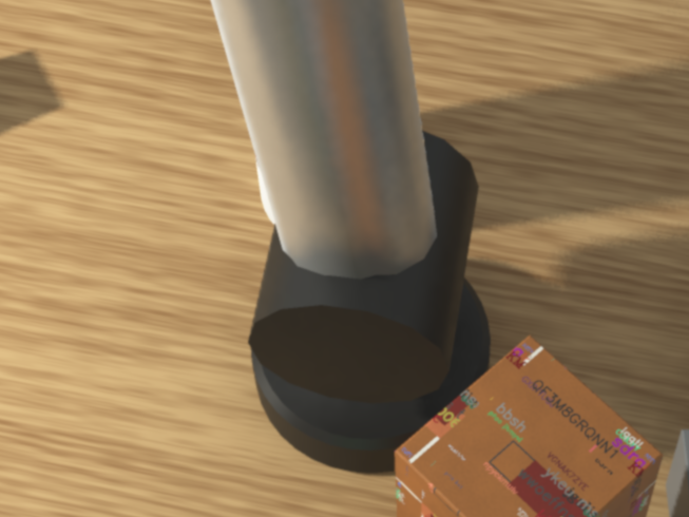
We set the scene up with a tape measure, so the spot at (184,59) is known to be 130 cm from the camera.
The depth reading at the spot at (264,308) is 100 cm.
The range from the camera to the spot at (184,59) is 130 cm.
